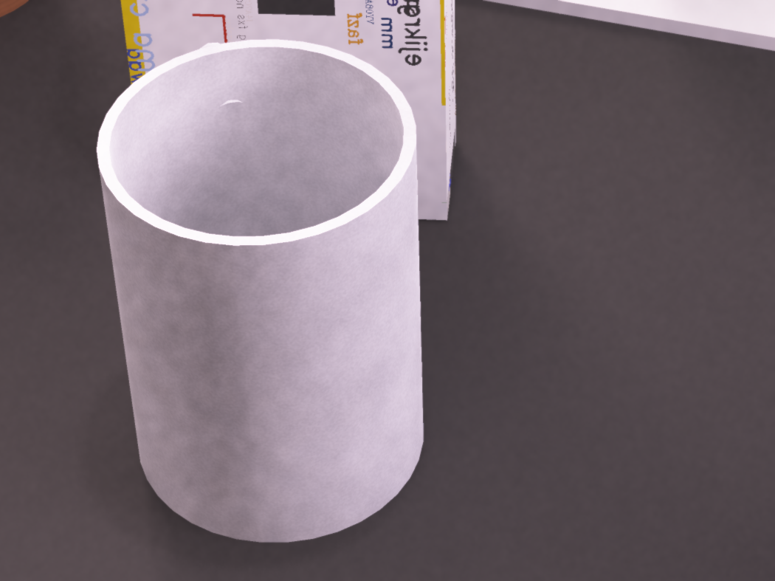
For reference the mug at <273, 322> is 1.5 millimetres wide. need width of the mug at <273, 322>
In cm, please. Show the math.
1.5 millimetres can't be right, so I'll go by the picture.
Distance from the camera ≈ 61.8 cm
Endpoints: (117, 294), (419, 287)
Apparent size = √((419 - 117)² + (294 - 287)²) = 302 px
Focal length ≈ 2470 px
Actual size = distance from the camera · apparent size / focal length = 61.8 · 302 / 2470 = 7.6 cm
